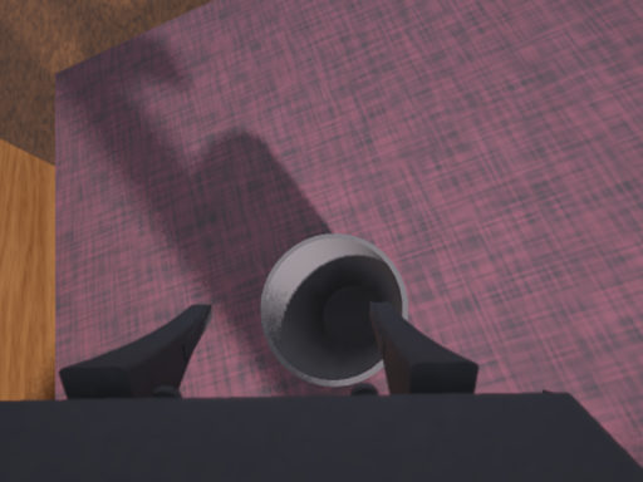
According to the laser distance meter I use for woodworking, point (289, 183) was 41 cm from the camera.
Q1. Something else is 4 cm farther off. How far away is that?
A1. 45 cm

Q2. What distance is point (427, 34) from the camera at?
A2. roughly 43 cm

